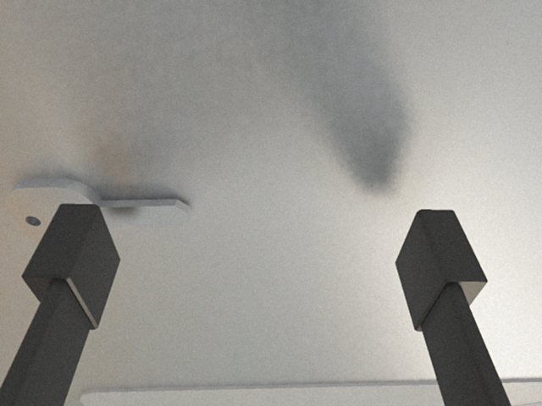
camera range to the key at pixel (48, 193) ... 3.9 inches
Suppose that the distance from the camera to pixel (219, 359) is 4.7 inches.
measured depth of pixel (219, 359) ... 4.7 inches
